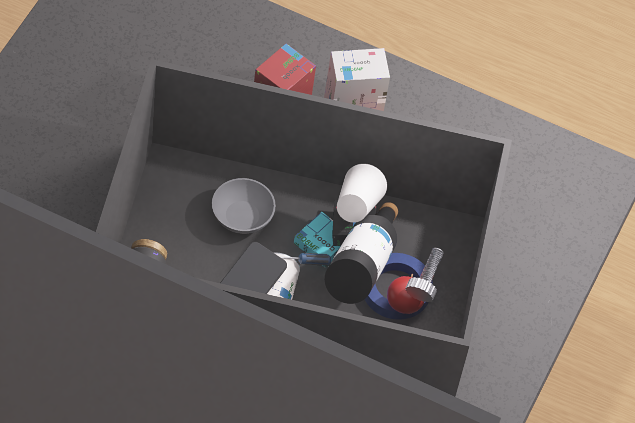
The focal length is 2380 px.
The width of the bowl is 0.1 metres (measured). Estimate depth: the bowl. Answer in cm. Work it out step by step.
Real span ≈ 10.0 cm (your figure)
Endpoints: (212, 206), (275, 206)
Apparent span = 275 - 212 = 63 px
Distance = focal length * real span / apparent span = 2380 * 10.0 / 63 = 377.8 cm
